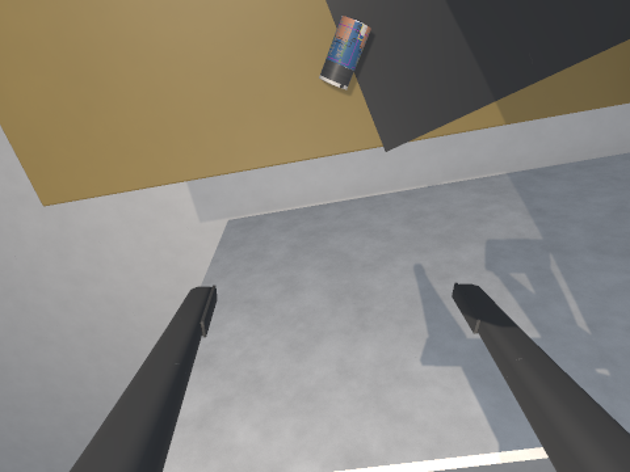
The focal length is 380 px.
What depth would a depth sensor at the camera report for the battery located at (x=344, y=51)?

0.305 meters

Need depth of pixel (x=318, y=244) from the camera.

0.9 meters

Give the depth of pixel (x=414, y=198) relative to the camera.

1.043 meters

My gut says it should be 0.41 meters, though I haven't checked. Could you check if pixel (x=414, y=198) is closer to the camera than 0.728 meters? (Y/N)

N

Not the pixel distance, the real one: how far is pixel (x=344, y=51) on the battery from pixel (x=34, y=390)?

1.728 meters

